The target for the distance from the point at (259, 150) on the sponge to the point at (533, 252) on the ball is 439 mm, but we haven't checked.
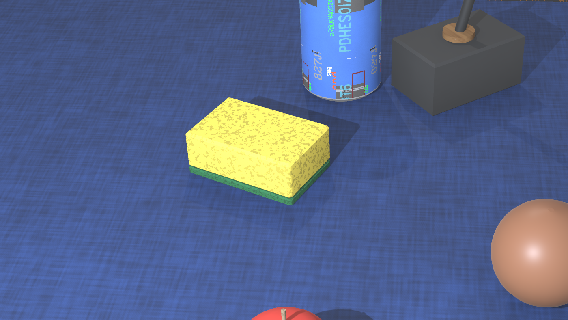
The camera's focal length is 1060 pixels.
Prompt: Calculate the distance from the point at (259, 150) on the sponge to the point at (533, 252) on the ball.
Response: It comes to 219 mm.

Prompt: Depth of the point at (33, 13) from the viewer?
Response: The point at (33, 13) sits about 1031 mm away.

